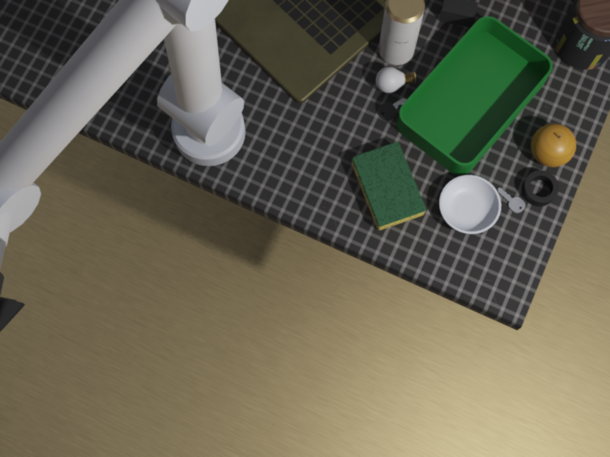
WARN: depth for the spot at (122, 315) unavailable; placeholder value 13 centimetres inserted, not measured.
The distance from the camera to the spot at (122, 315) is 204 centimetres.
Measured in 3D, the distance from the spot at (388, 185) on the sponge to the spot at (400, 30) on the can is 21.3 centimetres.
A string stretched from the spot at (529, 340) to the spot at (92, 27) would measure 123.7 centimetres.
